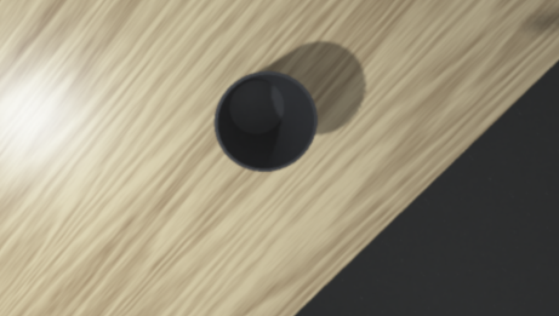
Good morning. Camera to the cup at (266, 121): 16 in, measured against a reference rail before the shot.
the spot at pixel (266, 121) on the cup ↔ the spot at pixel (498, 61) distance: 9 in
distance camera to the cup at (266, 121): 16 in
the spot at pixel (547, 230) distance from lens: 54 in
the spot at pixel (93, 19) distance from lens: 14 in
